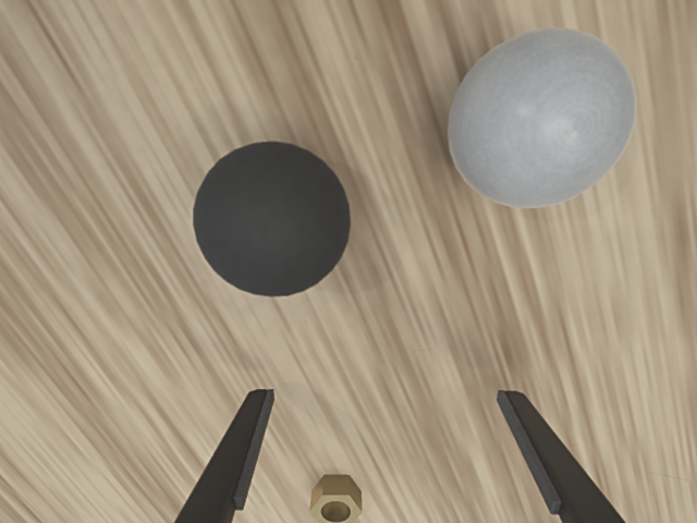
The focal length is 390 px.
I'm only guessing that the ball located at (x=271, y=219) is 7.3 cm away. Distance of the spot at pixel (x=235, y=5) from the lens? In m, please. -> about 0.111 m
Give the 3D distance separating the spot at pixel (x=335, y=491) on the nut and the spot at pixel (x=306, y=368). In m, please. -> about 0.056 m
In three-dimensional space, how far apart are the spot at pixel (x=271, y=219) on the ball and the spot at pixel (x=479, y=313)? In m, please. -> about 0.09 m
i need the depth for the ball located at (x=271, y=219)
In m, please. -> about 0.089 m
